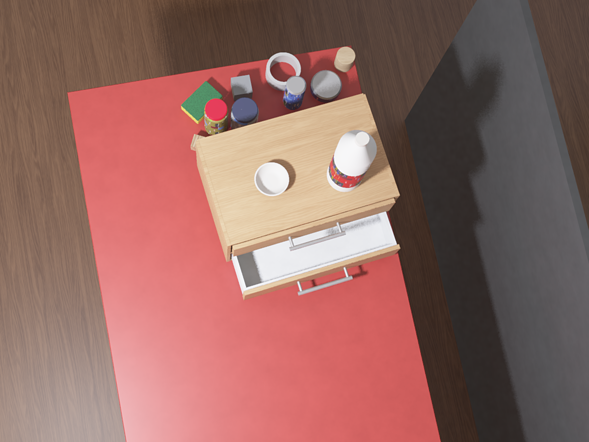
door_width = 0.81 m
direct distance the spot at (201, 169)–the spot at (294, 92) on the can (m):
0.32
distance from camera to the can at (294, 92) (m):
2.6
